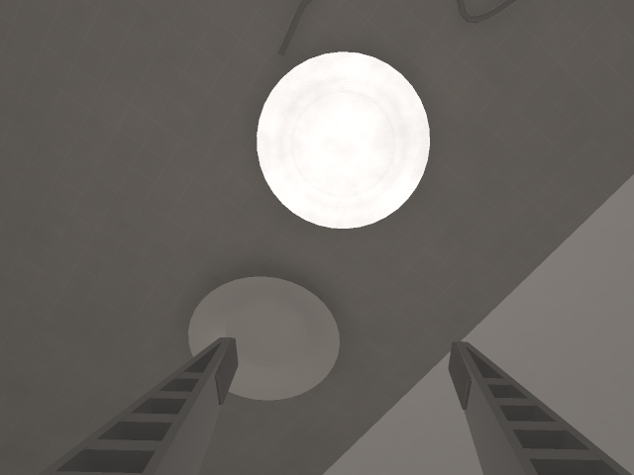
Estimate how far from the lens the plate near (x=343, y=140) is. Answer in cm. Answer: 34.6
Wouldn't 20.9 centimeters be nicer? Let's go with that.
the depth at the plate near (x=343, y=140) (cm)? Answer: 34.6
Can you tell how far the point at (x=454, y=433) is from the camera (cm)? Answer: 155.2
